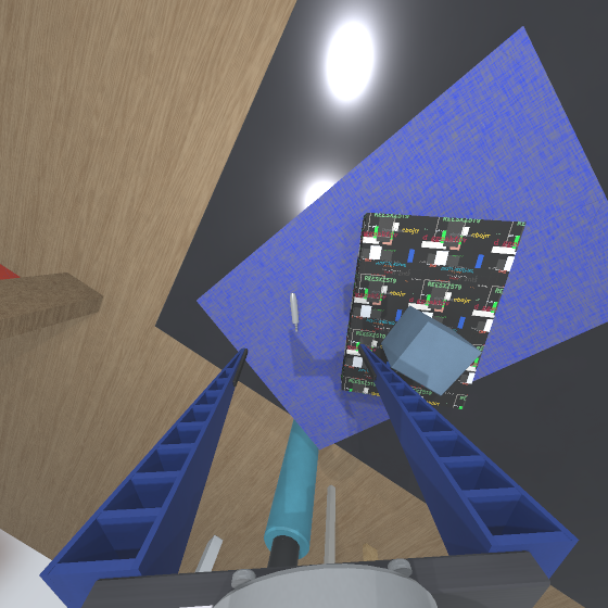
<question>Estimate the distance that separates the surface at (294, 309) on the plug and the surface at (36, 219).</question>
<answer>It comes to 195.2 cm.</answer>
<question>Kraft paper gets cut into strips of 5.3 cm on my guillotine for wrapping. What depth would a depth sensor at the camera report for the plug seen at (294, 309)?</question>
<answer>It's about 29.9 cm away.</answer>
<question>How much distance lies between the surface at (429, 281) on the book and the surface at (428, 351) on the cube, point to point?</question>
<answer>Straight line: 8 cm.</answer>
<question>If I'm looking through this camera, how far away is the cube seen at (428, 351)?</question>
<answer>The depth is 20.4 cm.</answer>
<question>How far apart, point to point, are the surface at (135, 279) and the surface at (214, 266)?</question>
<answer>~134.6 cm</answer>
